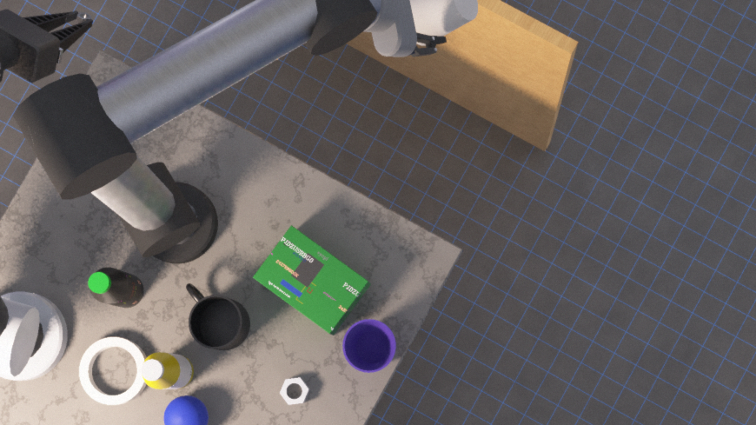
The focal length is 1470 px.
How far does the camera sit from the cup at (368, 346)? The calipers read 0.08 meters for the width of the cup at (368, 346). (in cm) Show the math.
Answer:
True size = 8.0 cm (your figure)
Edge pixels: (350, 364), (388, 327)
Size in pixels = sqrt((388 - 350)^2 + (364 - 327)^2) = 53 px
Depth = focal length * true size / size in pixels = 1470 * 8.0 / 53 = 221.9 cm
